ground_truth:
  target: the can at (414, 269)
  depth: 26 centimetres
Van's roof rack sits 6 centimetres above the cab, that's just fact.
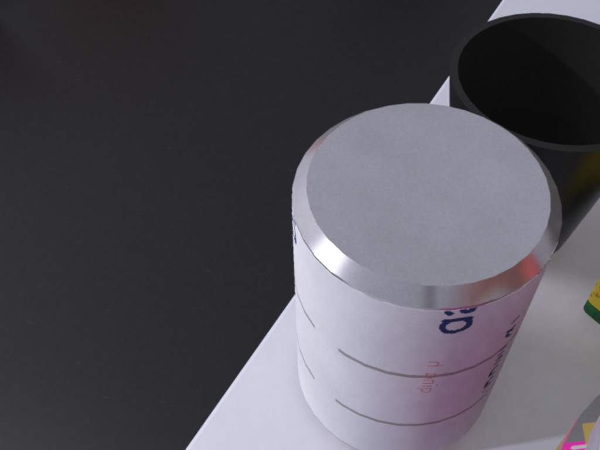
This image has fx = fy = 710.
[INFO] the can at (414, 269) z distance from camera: 26 centimetres.
